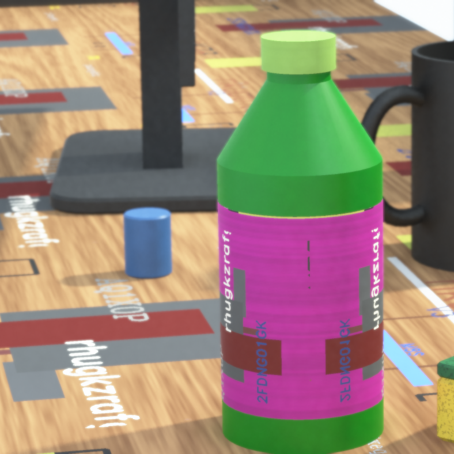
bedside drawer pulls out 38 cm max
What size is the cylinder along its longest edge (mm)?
37 mm
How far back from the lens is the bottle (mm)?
883 mm
